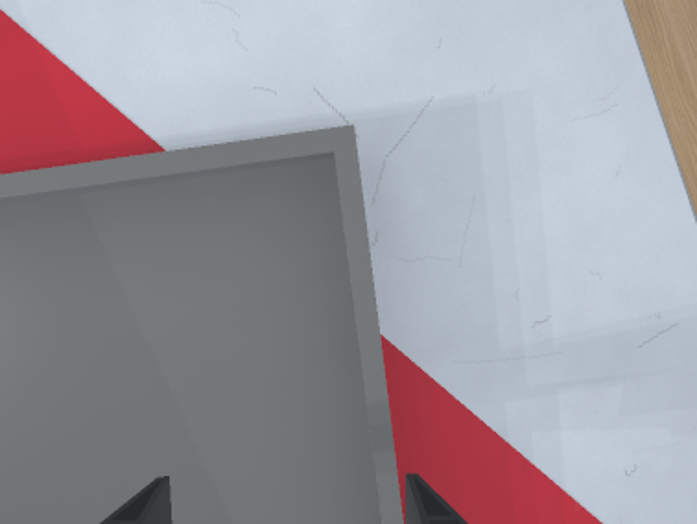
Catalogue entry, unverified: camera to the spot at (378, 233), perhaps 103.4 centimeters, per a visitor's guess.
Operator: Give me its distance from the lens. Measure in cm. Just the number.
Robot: 18.4
